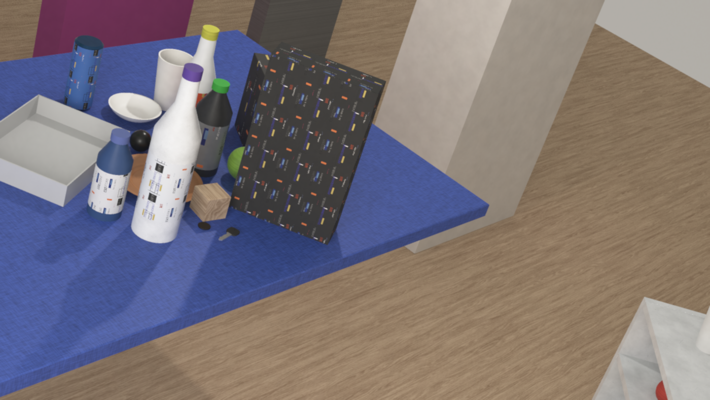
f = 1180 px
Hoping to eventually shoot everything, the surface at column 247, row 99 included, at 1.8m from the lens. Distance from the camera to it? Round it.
About 2.3m from the camera.
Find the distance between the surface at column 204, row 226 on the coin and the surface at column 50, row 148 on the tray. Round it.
Close to 0.3m.
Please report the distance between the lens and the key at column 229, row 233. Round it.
Maybe 2m.
